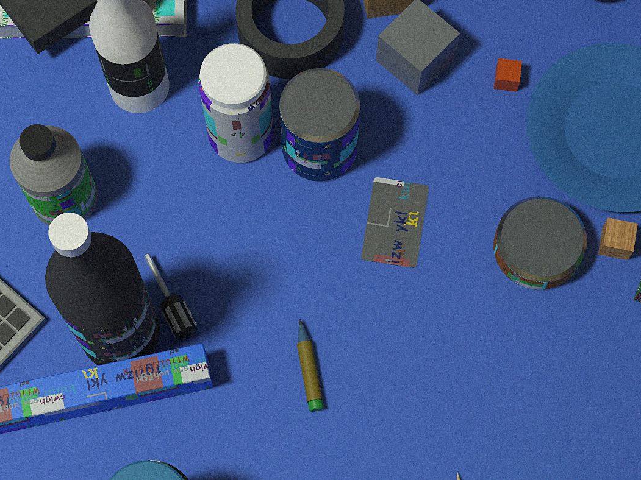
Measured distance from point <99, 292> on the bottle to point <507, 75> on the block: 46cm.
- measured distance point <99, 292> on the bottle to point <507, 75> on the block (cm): 46
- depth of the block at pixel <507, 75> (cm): 133.6
